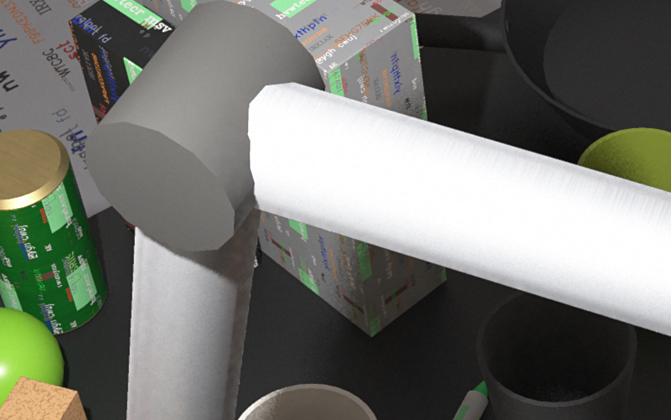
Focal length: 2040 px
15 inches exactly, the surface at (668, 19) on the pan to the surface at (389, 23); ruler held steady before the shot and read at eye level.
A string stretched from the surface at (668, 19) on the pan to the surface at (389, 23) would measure 15 inches.
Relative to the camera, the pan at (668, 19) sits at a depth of 58.7 inches.
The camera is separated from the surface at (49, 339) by 50.4 inches.
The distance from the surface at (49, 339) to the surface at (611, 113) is 16.9 inches.
